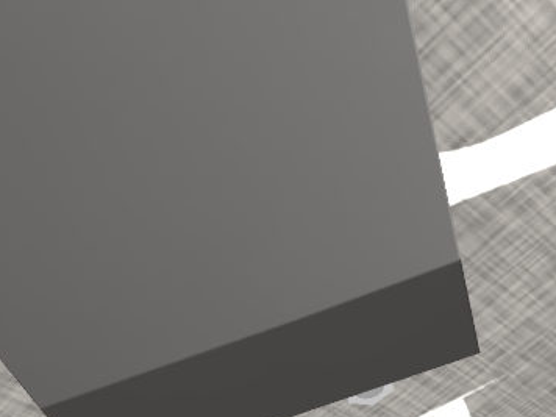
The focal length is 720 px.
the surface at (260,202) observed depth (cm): 20.9
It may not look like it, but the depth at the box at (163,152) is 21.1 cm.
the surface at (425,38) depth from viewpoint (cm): 24
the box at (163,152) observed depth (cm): 21.1
